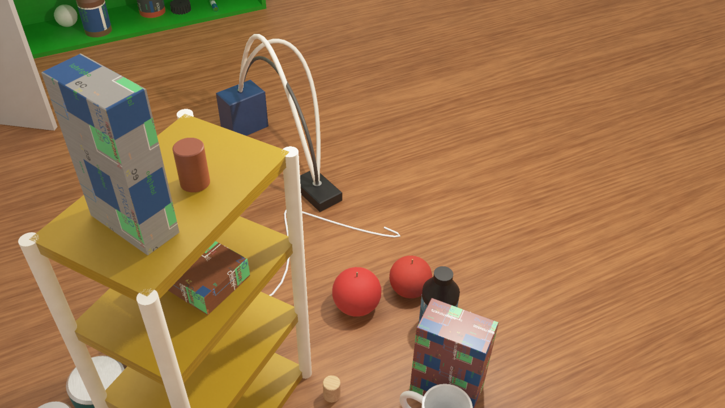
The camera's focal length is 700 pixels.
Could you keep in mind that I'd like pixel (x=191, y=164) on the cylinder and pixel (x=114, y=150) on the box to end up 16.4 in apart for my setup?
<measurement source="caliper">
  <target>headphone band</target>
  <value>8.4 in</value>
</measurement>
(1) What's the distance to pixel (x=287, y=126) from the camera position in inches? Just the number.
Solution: 61.7
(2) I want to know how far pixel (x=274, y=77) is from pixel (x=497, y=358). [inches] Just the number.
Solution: 36.2
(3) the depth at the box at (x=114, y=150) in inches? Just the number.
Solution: 23.1
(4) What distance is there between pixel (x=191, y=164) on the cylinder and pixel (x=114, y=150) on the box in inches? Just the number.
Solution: 5.1
